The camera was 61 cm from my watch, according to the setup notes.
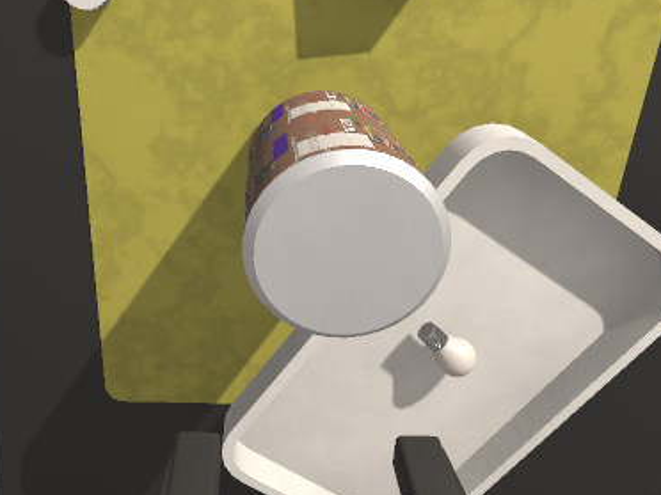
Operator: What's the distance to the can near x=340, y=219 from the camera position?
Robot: The can near x=340, y=219 sits about 20.5 cm away.
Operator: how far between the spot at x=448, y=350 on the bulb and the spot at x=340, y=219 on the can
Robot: About 16.6 cm apart.
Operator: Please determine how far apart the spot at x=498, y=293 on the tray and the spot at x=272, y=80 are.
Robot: It comes to 17.4 cm.
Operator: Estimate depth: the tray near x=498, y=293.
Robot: It's roughly 35.2 cm from the lens.
